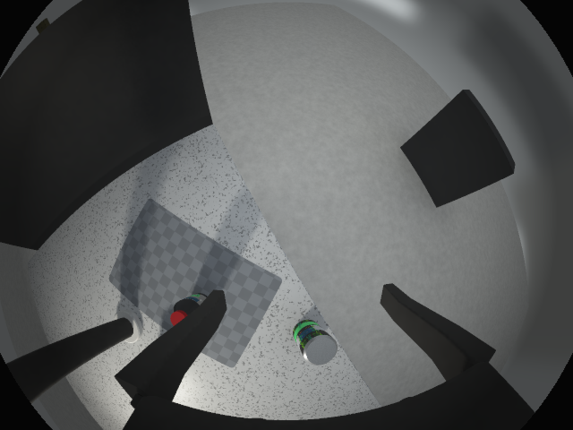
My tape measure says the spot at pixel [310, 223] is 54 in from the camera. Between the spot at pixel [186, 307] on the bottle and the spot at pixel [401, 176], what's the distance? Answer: About 74.5 in
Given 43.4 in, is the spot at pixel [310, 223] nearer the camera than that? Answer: No
